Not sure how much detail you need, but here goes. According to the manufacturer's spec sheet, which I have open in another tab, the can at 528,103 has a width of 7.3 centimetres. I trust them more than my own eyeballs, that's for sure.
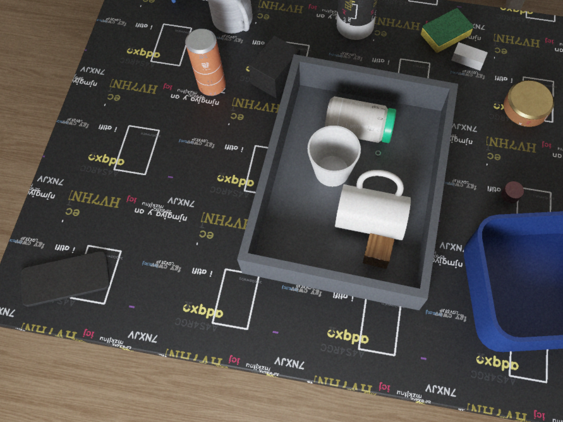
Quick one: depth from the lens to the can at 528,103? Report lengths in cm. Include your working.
Actual size: about 7.3 cm (given)
Opposite edges: (509, 90), (547, 116)
Size in pixels = sqrt((547 - 509)^2 + (116 - 90)^2) = 46 px
Focal length: about 590 px
Depth = focal length * actual size / size in pixels = 590 * 7.3 / 46 = 93.6 cm
